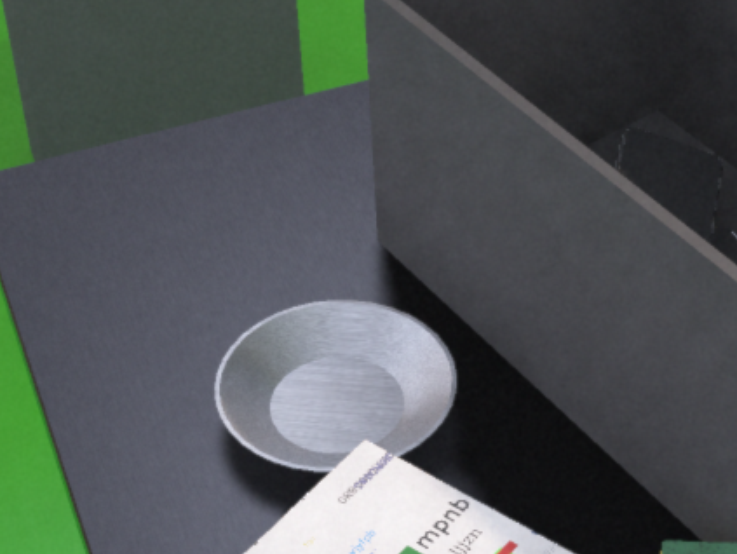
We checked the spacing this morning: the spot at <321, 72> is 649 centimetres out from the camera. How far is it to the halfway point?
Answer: 324.5 centimetres.
